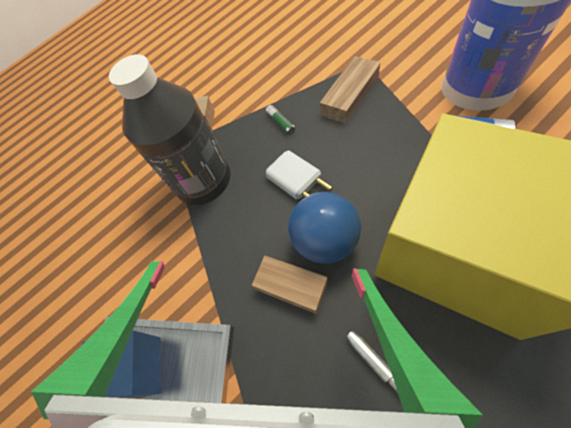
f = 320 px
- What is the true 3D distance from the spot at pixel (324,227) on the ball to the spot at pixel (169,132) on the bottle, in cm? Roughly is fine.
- 14cm.
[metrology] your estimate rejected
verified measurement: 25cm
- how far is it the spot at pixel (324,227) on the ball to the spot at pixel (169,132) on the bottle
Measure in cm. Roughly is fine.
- 25cm.
